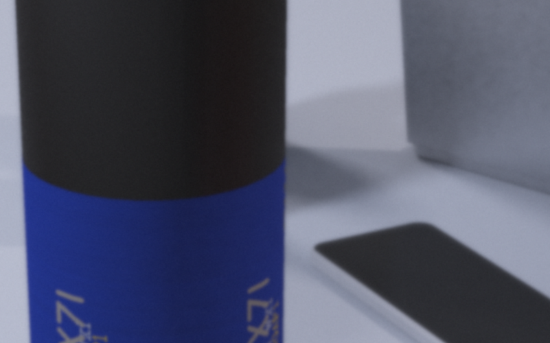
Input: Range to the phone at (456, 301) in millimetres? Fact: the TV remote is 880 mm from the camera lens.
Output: 849 mm
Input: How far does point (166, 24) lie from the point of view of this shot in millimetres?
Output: 554 mm
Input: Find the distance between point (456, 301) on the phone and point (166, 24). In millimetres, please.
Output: 333 mm
